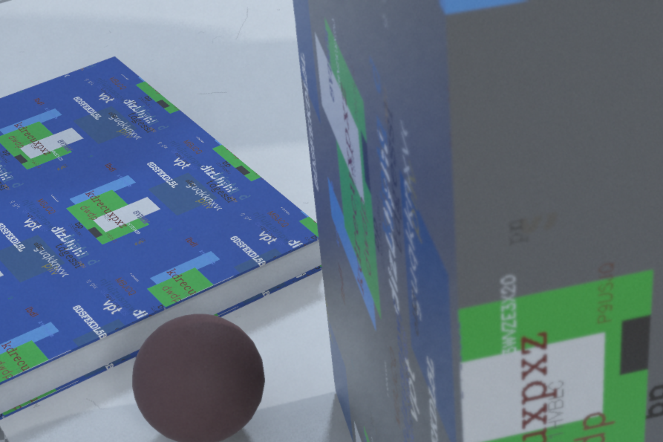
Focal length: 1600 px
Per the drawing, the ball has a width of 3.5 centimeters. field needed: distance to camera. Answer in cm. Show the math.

Physical span ≈ 3.5 cm, as given
Opposite edges: (152, 426), (244, 333)
Span in pixels = sqrt((244 - 152)^2 + (426 - 333)^2) = 131 px
Depth = focal length * physical span / span in pixels = 1600 * 3.5 / 131 = 42.7 cm
